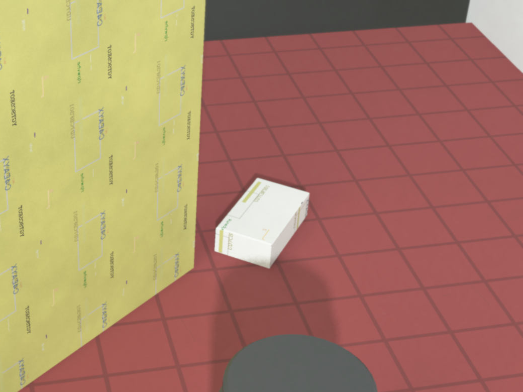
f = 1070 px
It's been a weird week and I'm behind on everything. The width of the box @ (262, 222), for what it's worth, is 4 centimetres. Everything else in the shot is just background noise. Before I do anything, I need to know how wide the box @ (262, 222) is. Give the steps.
Actual size ~ 4.0 cm, as given
No estimate is needed, so the answer is 4.0 cm.
